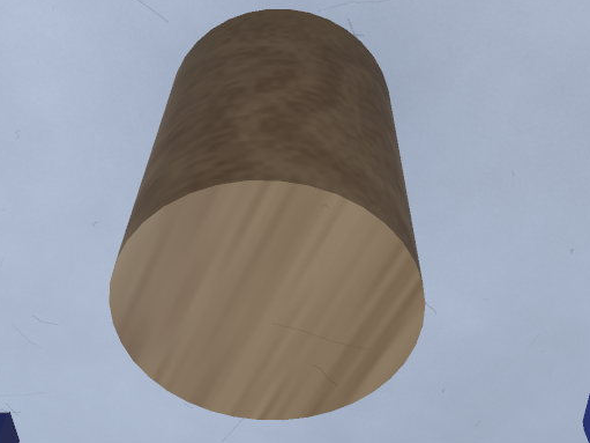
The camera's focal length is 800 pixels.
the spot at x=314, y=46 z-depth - 19.4 cm
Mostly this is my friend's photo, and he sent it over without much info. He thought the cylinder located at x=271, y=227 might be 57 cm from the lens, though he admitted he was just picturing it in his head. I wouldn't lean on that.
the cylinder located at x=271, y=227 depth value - 14.7 cm
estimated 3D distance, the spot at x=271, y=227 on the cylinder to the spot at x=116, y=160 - 10.5 cm
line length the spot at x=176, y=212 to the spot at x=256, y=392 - 4.9 cm
